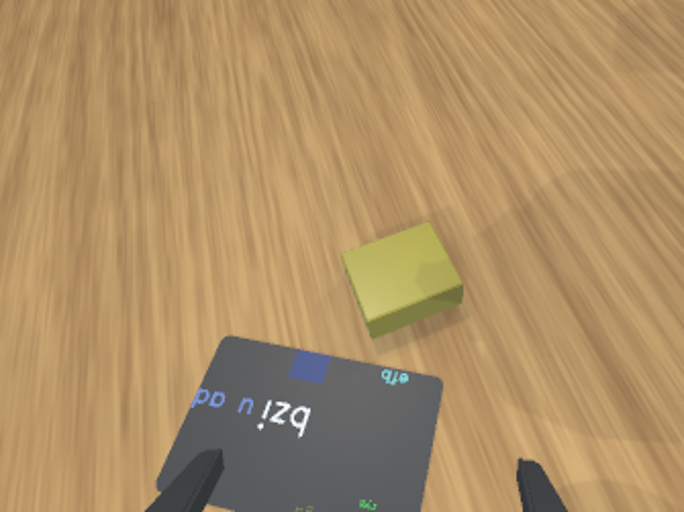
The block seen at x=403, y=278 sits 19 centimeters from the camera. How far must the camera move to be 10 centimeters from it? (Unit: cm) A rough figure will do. 9
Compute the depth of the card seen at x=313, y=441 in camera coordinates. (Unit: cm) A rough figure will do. 18
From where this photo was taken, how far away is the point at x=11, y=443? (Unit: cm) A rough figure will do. 20
